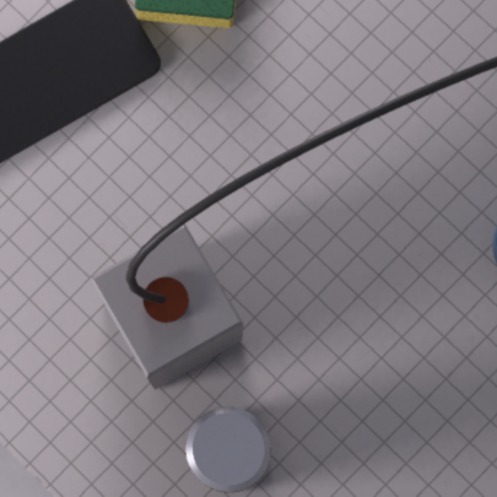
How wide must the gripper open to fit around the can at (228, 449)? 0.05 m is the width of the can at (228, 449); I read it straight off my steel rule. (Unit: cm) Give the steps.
Real span: about 5.0 cm, as given
No estimate is needed, so the answer is 5.0 cm.
